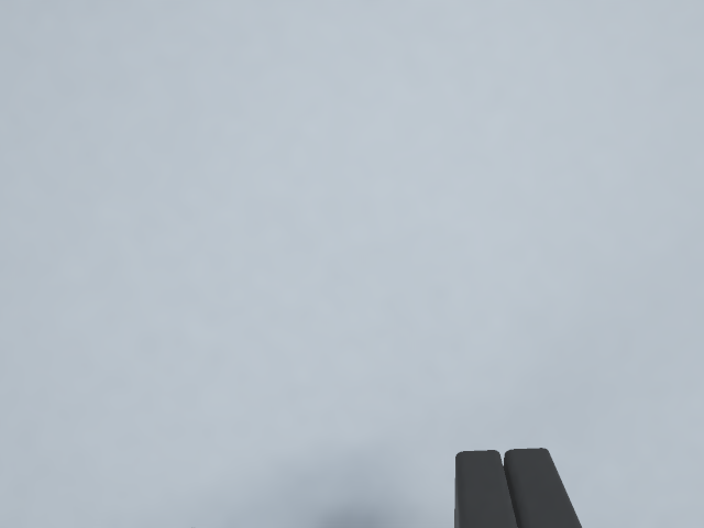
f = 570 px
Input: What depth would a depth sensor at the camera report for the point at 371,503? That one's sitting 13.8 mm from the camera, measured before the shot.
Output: About 13.8 centimeters, going by the photo. Is 13.8 mm a typo?
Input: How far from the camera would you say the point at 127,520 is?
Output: about 14.6 centimeters
